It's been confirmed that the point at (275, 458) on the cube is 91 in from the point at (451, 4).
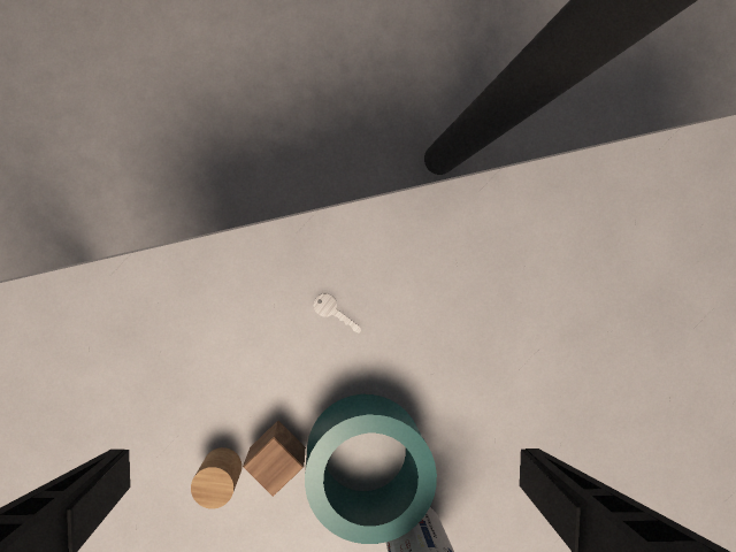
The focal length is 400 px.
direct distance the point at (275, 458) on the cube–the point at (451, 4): 91 in
